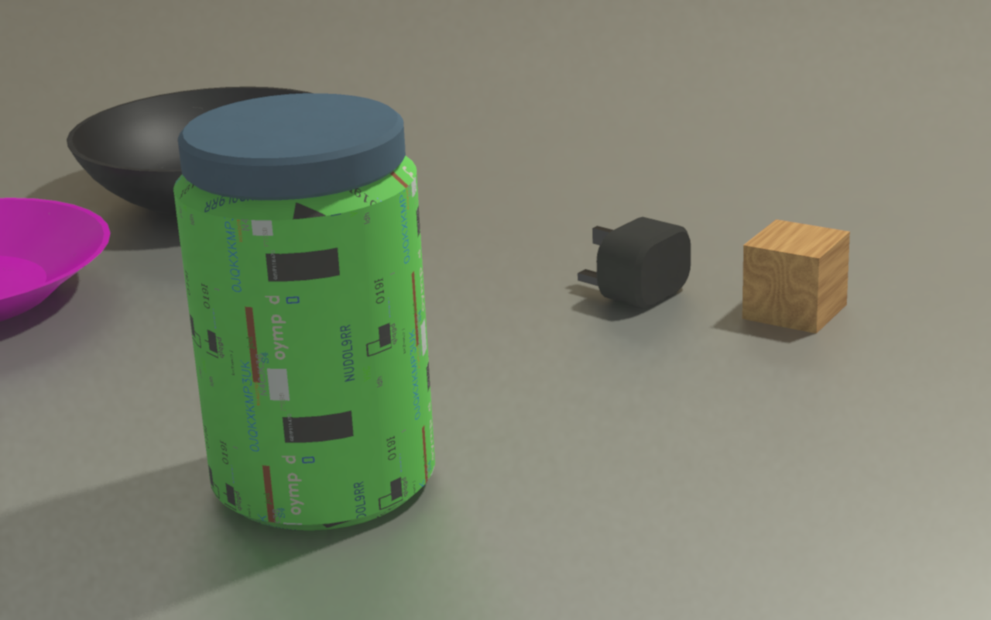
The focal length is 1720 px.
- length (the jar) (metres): 0.159
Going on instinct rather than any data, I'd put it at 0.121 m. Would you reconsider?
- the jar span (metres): 0.159
